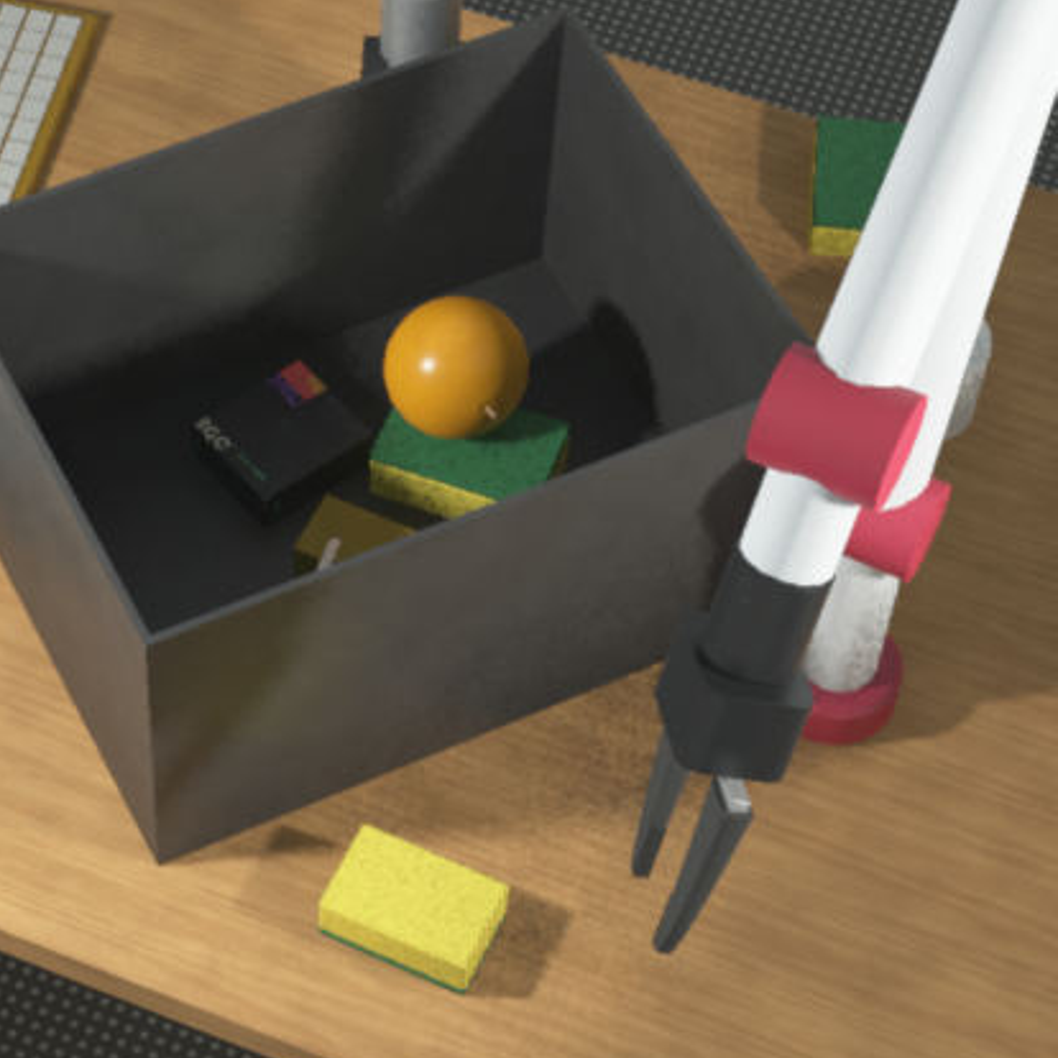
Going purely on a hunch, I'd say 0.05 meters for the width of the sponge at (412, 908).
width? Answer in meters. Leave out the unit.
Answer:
0.06
